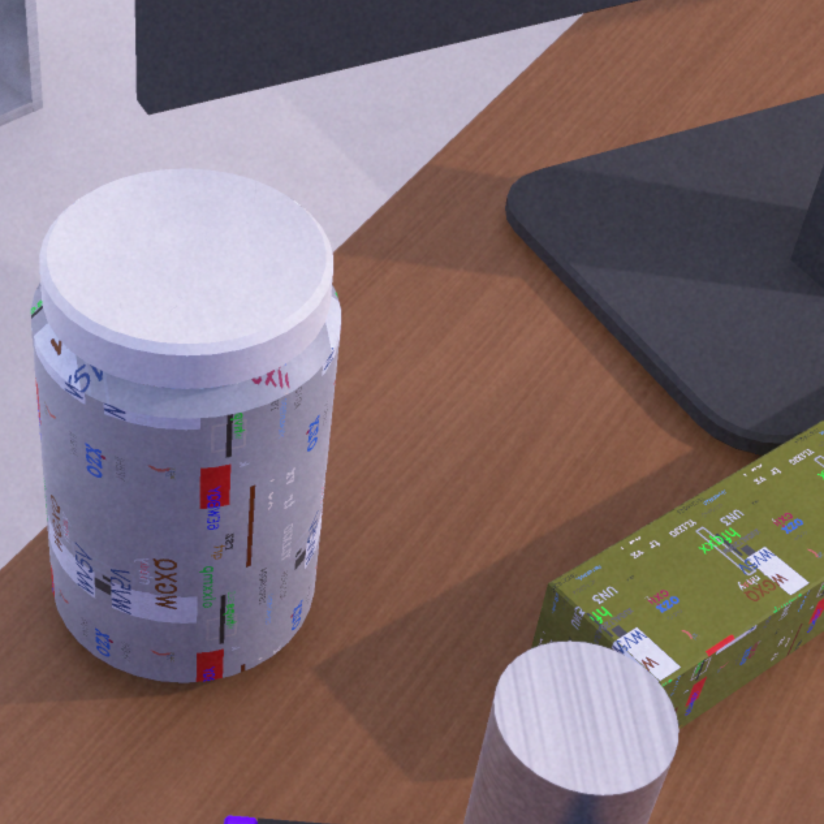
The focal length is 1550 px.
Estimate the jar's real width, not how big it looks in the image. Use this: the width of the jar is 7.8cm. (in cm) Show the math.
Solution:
Physical span = 7.8 cm, as given
Answer: 7.8 cm
